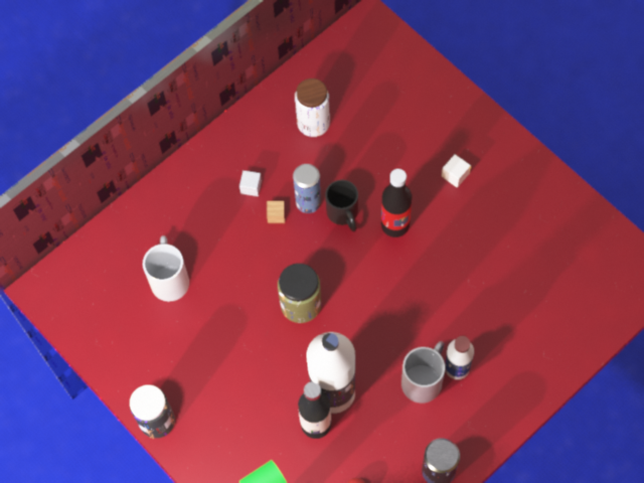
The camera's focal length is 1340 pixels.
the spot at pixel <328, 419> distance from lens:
2.56 m
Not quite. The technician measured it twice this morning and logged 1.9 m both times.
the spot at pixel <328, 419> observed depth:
1.9 m
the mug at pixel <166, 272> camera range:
2.06 m
